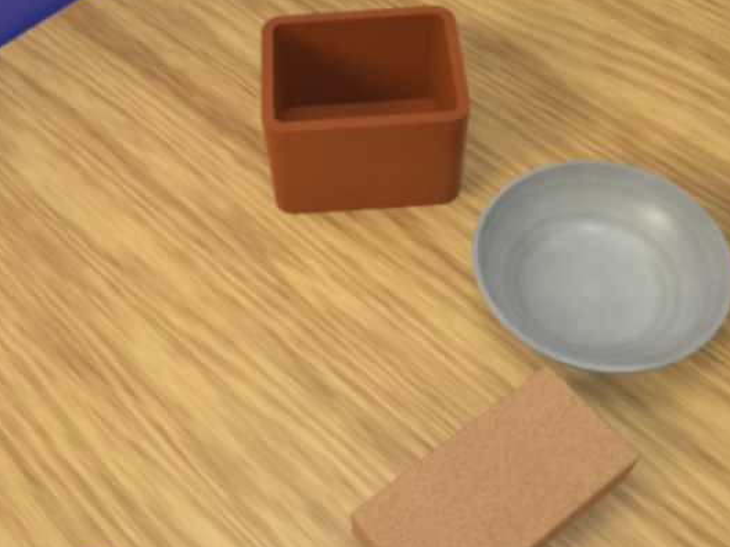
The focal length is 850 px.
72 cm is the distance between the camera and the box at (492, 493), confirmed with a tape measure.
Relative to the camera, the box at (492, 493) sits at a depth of 72 cm.
